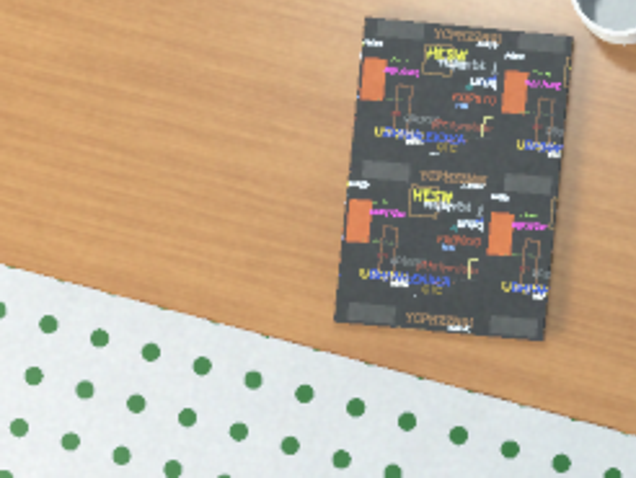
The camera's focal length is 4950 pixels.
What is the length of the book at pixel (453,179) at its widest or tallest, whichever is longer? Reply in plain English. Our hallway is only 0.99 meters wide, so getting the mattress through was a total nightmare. I'd say 0.23 meters.
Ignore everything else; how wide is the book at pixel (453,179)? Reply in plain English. I'd put it at 0.16 meters.
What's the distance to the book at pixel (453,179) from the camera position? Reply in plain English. About 3.77 meters from the camera.
